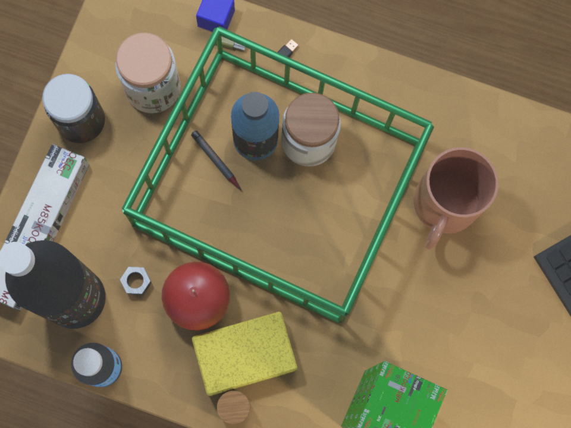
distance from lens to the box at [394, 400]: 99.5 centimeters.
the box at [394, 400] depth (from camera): 99.5 centimeters
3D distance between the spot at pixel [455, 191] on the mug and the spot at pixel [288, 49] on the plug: 28.3 centimeters
